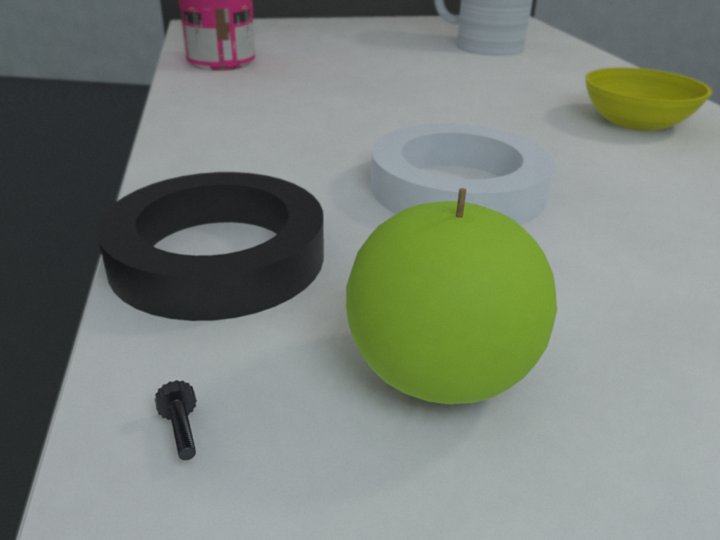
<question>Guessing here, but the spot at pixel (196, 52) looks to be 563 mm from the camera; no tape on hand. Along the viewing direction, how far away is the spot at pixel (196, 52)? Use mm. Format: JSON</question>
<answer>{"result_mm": 615}</answer>
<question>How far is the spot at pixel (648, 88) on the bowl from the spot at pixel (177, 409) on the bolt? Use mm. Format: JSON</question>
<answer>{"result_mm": 498}</answer>
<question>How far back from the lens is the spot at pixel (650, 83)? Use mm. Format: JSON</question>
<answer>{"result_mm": 544}</answer>
